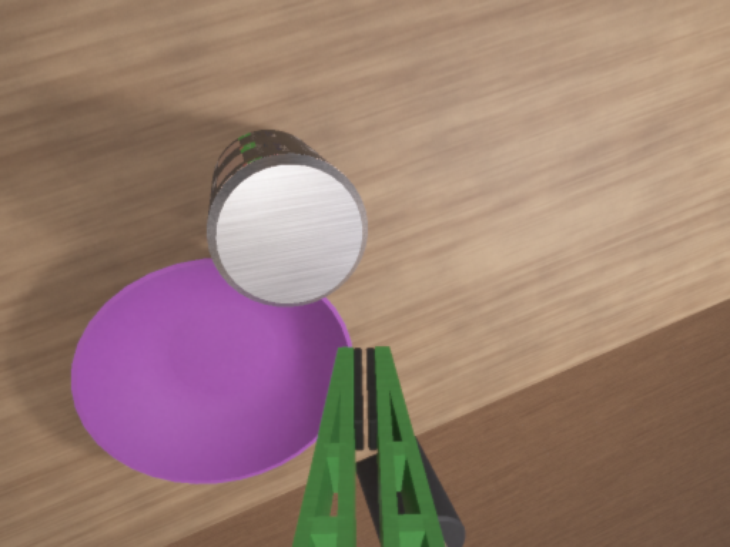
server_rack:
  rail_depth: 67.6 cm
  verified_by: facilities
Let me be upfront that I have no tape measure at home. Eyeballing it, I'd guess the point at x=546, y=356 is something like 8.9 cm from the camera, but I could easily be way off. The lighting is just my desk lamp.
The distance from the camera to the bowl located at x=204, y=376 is 33.9 cm.
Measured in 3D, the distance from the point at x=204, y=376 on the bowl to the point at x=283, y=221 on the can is 19.1 cm.
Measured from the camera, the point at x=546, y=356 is 43.7 cm away.
